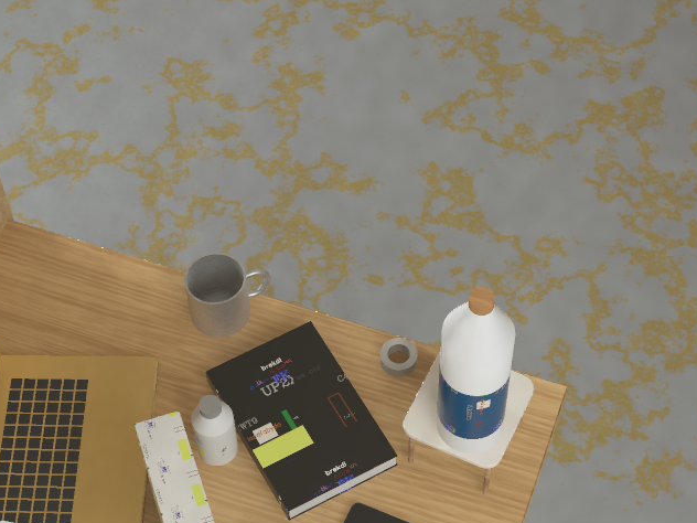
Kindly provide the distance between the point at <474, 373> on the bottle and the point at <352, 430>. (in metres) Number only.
0.33
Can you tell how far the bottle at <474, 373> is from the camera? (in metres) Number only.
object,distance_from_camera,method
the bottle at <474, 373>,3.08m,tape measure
3.08
